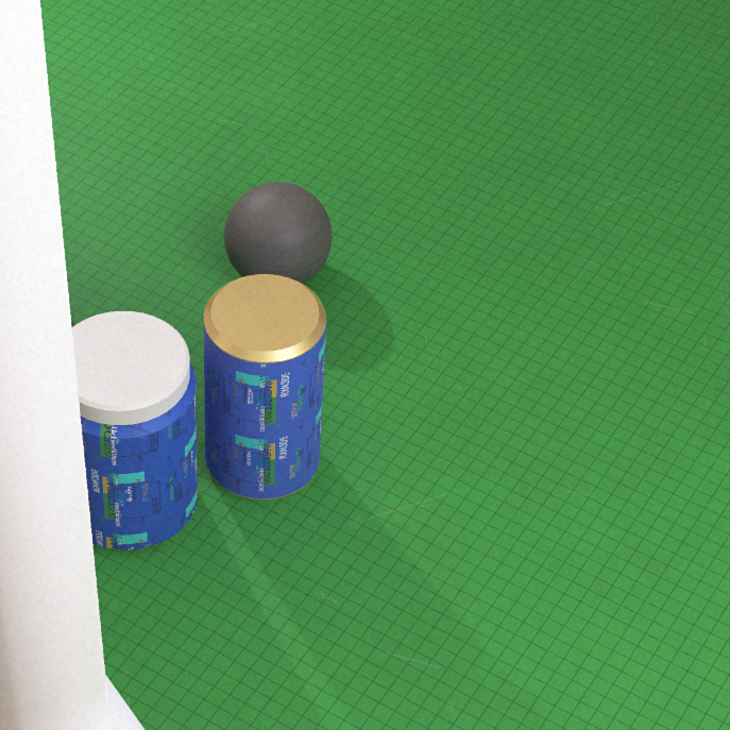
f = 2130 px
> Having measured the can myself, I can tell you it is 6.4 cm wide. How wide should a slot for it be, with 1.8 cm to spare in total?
8.2 cm
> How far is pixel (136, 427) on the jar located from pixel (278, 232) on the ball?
21.4 cm
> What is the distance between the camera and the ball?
127.3 cm
